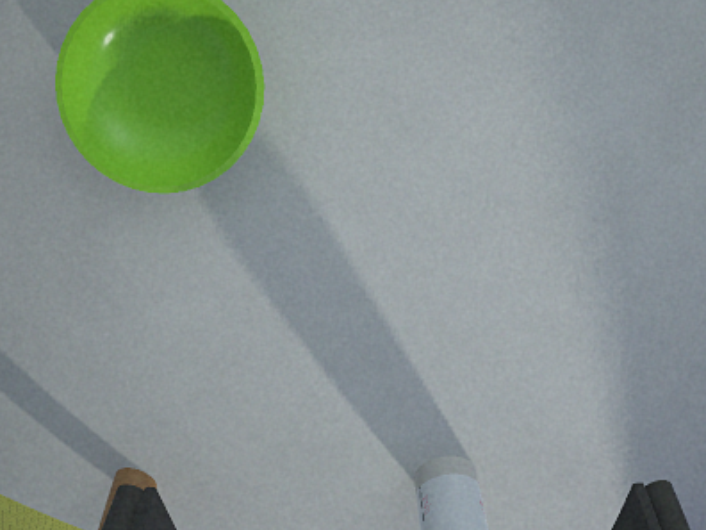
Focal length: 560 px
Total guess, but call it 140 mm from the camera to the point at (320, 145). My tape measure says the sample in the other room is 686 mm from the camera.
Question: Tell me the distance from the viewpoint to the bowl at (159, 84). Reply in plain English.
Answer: The depth is 218 mm.

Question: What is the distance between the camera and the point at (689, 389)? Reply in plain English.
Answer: 321 mm.

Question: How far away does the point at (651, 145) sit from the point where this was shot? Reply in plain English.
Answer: The point at (651, 145) sits about 234 mm away.

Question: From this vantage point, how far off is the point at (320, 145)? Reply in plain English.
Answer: It's about 237 mm away.

